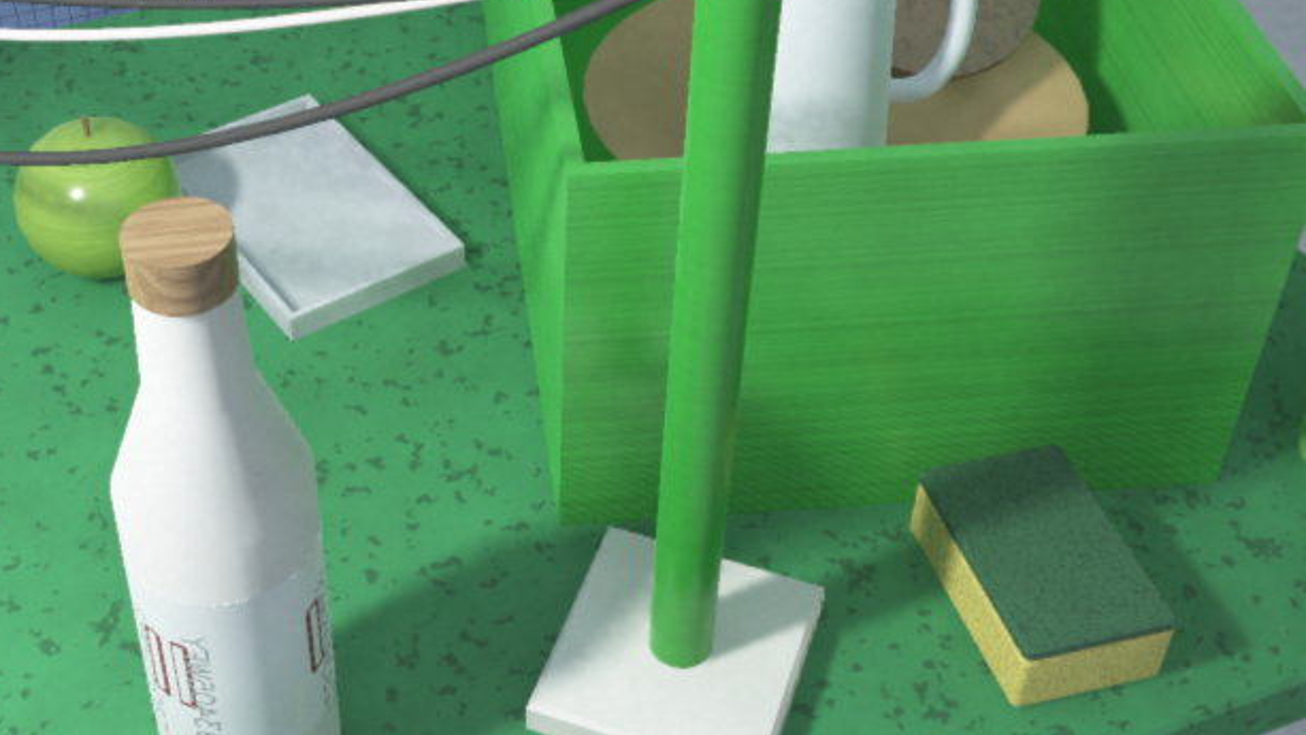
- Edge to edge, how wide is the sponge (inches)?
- 2.5 inches.
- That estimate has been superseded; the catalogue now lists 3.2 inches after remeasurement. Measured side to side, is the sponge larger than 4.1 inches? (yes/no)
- No.
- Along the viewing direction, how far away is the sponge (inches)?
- 32.6 inches.
